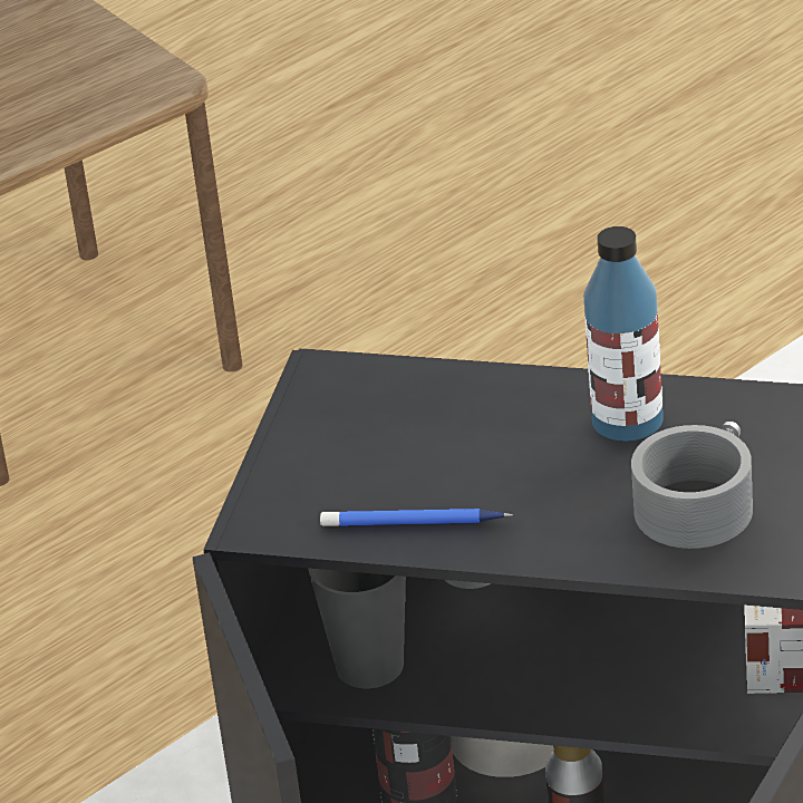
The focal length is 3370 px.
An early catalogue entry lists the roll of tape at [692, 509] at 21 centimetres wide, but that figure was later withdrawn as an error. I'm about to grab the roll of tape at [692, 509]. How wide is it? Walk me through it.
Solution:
Distance from the camera: about 253.9 cm
Edges: (633, 488), (751, 484)
Size in pixels = sqrt((751 - 633)^2 + (488 - 484)^2) = 118 px
Real size = distance from the camera * size in pixels / focal length = 253.9 * 118 / 3370 = 8.9 cm
